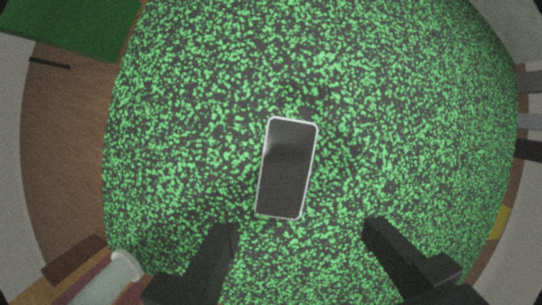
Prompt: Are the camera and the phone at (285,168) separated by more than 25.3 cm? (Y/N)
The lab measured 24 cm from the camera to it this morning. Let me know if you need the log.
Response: N.

